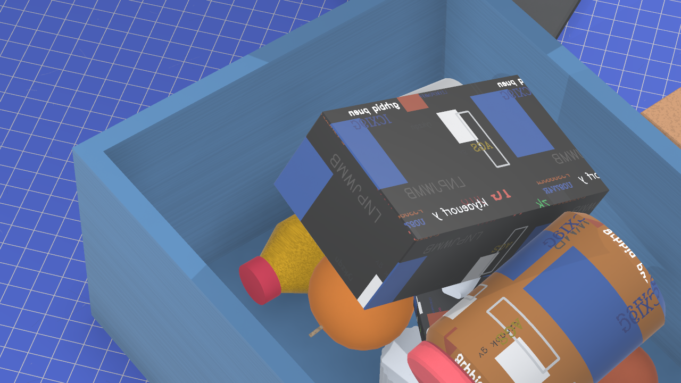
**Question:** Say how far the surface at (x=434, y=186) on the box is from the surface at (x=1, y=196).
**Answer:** About 41 cm, straight-line.

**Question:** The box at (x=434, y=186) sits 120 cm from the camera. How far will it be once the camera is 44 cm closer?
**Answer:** Going by the figure you gave, it's 76 cm.

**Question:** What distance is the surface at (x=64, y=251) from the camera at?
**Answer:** 145 cm.

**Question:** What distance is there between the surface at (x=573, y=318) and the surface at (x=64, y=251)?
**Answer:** 40 cm

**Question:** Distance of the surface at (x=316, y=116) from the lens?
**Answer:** 141 cm from the camera.

